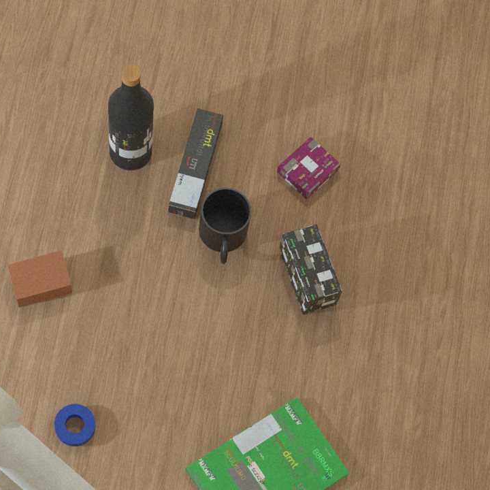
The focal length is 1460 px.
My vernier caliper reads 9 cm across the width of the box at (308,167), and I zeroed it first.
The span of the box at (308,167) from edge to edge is 9 cm.
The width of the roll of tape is 7 cm.
